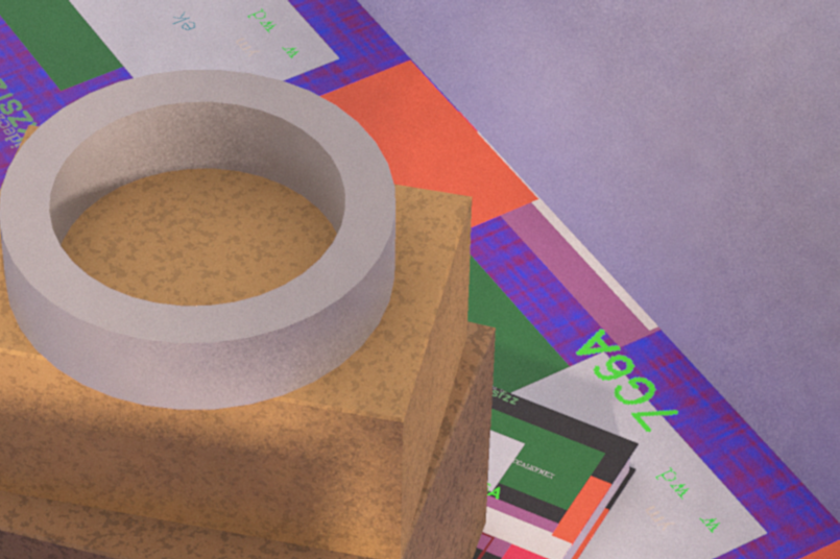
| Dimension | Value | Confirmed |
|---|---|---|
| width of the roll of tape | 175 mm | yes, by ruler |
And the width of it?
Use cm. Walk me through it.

Actual size = 17.5 cm, as given
Answer: 17.5 cm
